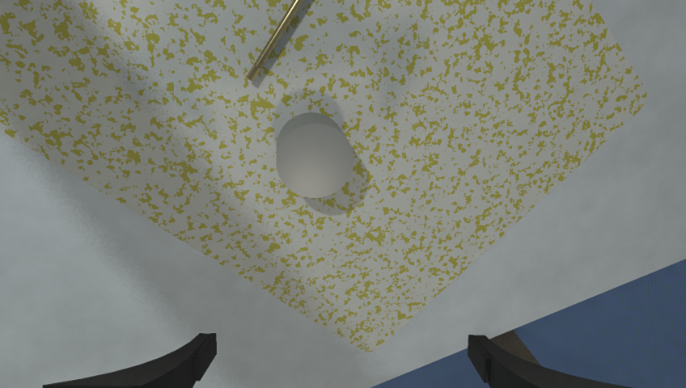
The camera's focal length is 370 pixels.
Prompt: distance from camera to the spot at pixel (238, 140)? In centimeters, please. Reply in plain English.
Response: Estimated at 26.9 cm.

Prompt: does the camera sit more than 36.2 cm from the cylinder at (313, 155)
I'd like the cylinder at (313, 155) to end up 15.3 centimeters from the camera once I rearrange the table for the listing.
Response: no

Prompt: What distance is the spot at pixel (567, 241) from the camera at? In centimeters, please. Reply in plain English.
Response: Its depth is about 35.4 cm.

